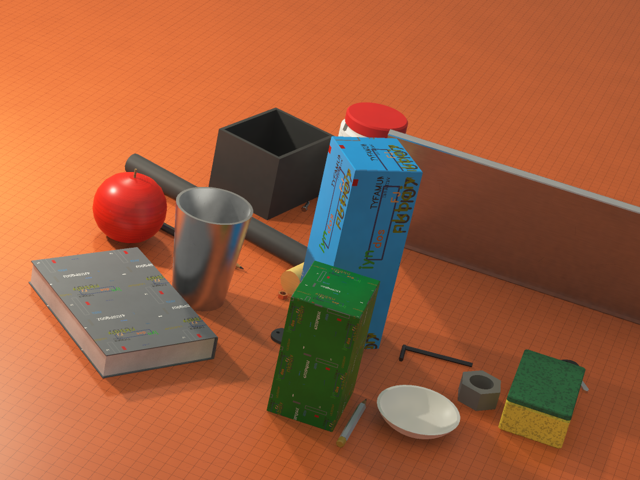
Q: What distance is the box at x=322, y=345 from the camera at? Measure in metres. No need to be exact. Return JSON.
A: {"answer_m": 1.5}
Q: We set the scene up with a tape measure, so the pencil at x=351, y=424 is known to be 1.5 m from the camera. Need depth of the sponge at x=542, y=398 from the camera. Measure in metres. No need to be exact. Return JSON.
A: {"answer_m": 1.5}
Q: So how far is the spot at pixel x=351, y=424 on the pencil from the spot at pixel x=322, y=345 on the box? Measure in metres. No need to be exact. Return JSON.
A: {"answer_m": 0.1}
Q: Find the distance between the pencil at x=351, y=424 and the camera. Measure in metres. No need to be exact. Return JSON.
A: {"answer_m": 1.5}
